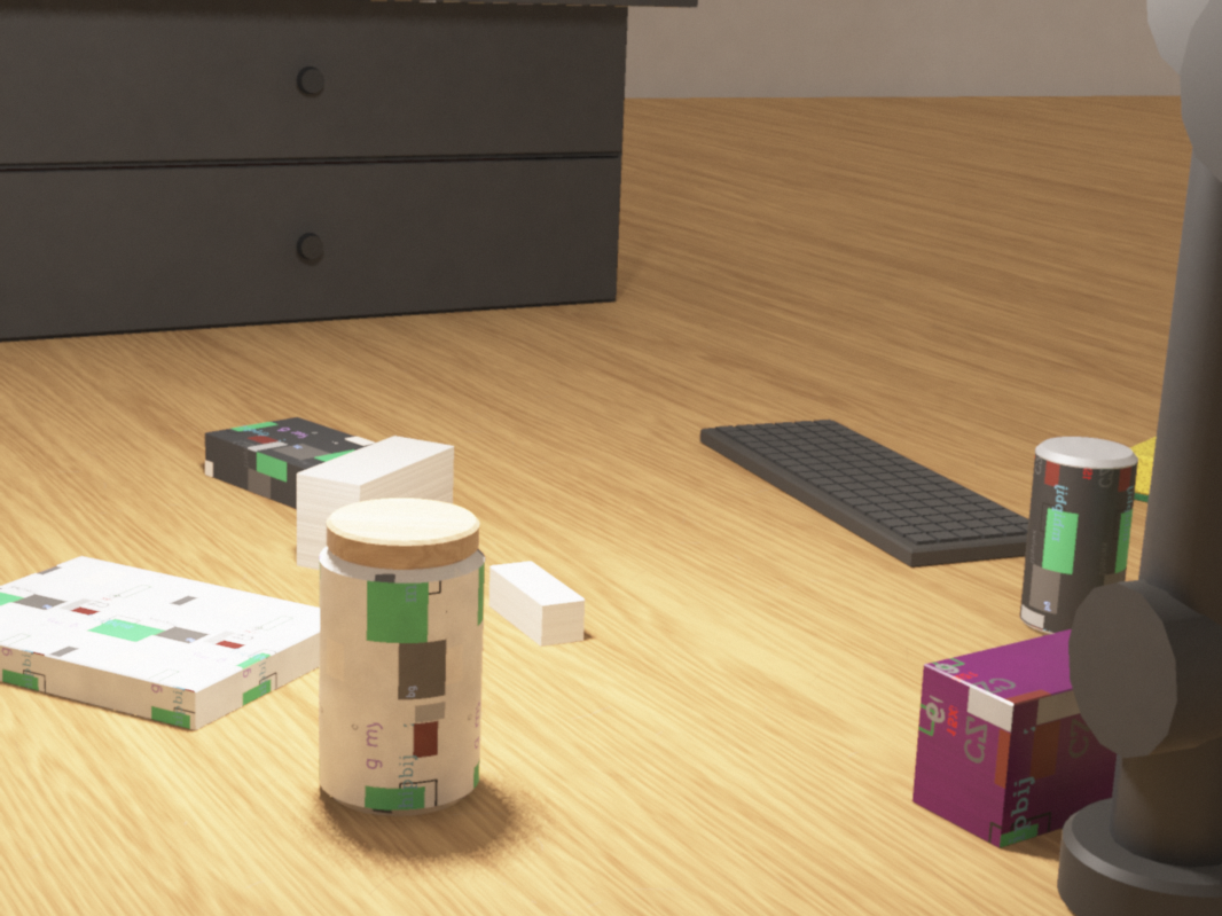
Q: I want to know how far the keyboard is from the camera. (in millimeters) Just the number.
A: 1610
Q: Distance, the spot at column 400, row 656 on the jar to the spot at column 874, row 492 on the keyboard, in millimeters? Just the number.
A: 656
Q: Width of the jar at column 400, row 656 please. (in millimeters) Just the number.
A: 80
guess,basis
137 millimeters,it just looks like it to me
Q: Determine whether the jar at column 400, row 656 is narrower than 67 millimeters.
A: No
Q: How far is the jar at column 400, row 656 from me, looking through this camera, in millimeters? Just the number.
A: 1016
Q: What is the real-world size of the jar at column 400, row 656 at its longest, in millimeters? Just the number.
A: 158
